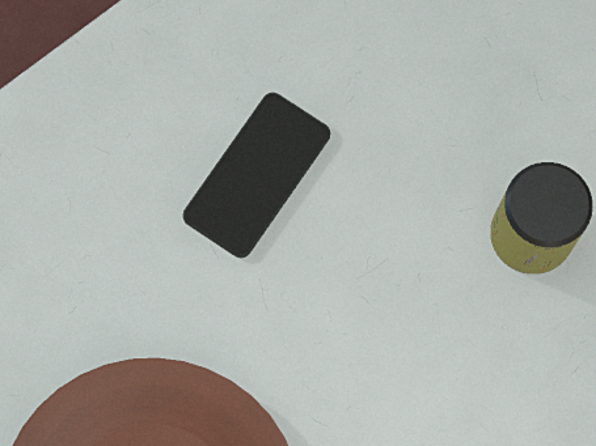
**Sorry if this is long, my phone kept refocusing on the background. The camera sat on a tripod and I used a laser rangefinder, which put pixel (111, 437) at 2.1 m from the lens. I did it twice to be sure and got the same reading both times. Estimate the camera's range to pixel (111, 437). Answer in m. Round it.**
2.1 m.

